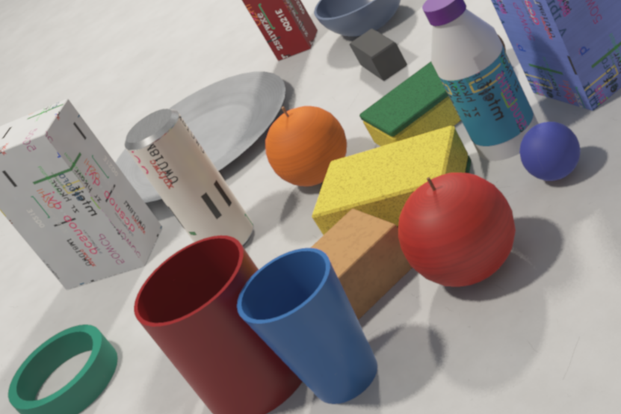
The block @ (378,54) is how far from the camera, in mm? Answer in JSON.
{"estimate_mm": 1006}
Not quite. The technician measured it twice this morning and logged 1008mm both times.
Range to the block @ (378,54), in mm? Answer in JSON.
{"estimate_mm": 1008}
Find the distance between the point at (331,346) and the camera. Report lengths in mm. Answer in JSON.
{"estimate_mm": 656}
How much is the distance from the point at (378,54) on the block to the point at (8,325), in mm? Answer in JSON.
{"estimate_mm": 449}
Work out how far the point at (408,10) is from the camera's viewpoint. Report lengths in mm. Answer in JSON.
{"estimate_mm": 1124}
